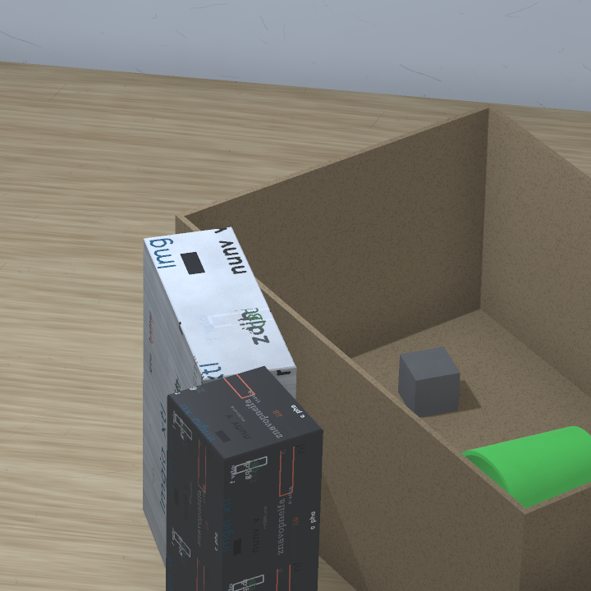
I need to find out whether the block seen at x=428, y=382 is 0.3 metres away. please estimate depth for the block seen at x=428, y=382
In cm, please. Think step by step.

Physical size ≈ 4.5 cm
Opposite edges: (398, 387), (459, 377)
Size in pixels = sqrt((459 - 398)^2 + (387 - 377)^2) = 62 px
Focal length ≈ 3830 px
Distance = focal length * physical size / size in pixels = 3830 * 4.5 / 62 = 278.0 cm
